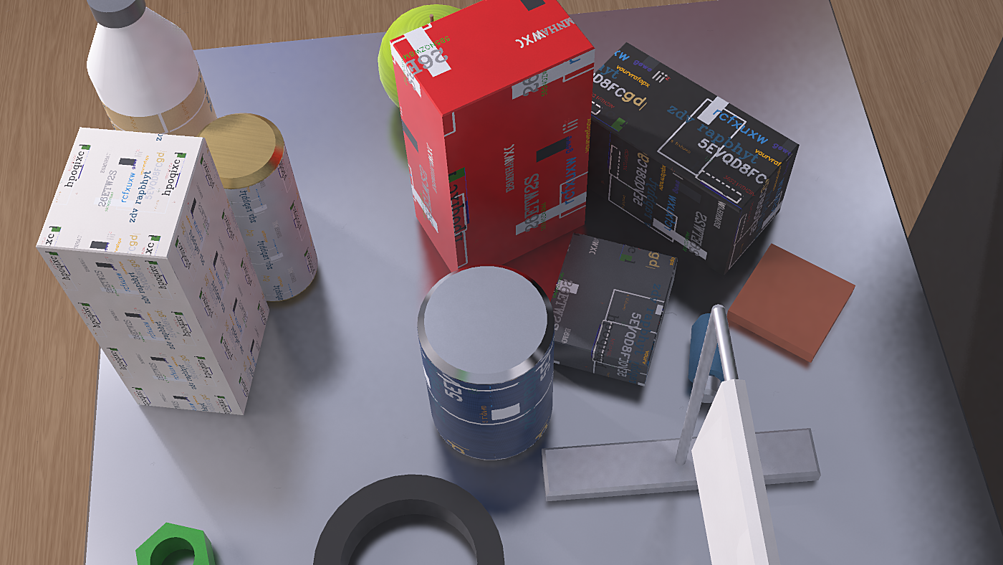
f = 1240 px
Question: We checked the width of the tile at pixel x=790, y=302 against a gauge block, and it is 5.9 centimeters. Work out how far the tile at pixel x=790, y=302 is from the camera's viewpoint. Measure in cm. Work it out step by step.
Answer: Physical size ≈ 5.9 cm (given)
Endpoints: (748, 279), (833, 324)
Apparent size = √((833 - 748)² + (324 - 279)²) = 96 px
Depth = focal length × physical size / apparent size = 1240 × 5.9 / 96 = 76.2 cm
